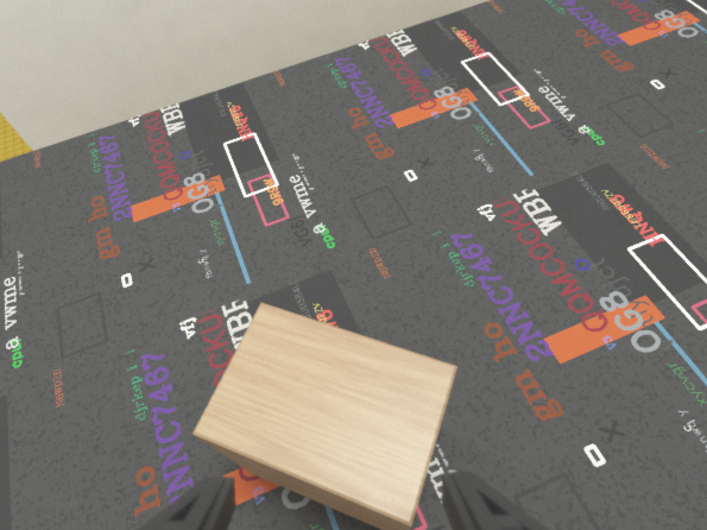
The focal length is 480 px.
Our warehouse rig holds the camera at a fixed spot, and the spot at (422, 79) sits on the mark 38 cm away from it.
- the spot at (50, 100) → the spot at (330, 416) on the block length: 57.9 cm.
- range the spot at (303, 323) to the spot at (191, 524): 10.7 cm.
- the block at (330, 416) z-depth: 16.1 cm.
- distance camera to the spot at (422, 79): 38 cm.
